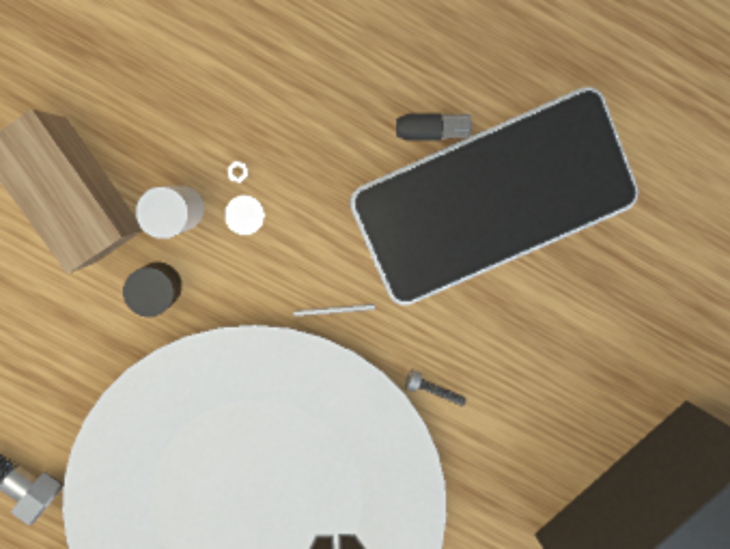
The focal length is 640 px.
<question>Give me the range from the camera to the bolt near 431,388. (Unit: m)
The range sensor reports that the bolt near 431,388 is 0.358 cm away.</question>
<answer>It looks closer to 0.358 meters, so I'd double-check that 0.358 cm.</answer>
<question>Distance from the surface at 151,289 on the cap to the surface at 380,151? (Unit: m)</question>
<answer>It's about 0.141 meters.</answer>
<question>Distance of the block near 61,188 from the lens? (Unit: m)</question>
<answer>The depth is 0.292 meters.</answer>
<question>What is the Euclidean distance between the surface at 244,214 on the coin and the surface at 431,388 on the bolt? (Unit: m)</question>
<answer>I'd say 0.141 meters.</answer>
